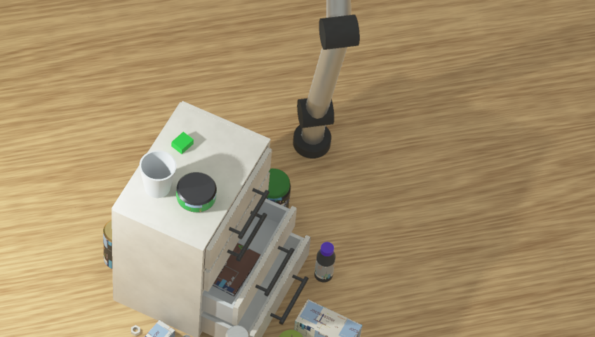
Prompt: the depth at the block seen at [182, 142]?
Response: 4.53m

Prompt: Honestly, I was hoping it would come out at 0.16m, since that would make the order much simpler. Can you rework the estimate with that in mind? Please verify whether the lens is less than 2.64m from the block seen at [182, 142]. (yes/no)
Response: no

